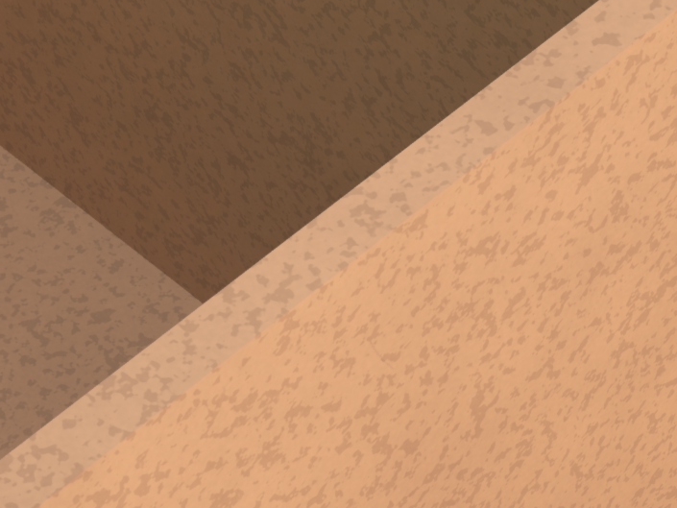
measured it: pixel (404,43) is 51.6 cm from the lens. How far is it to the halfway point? 25.8 cm.
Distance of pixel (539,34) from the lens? Approx. 49 cm.
